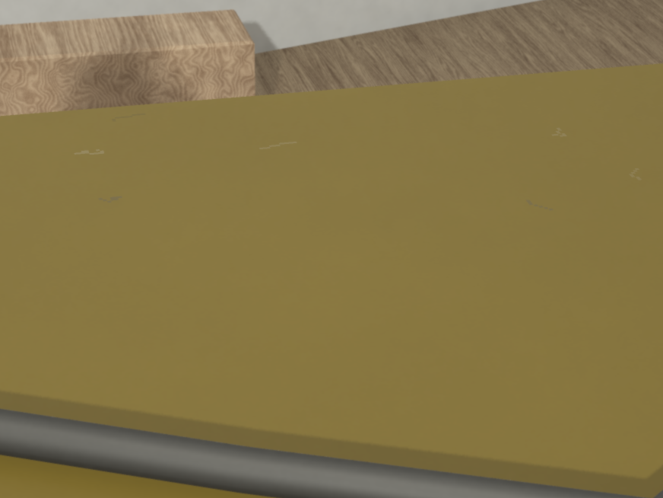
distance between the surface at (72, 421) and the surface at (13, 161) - 4 in.
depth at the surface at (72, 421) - 8.7 in.
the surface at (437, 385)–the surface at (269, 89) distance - 97 in.
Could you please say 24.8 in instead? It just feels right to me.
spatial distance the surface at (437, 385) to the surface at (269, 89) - 97 in.
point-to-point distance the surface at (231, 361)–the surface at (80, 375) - 0.9 in.
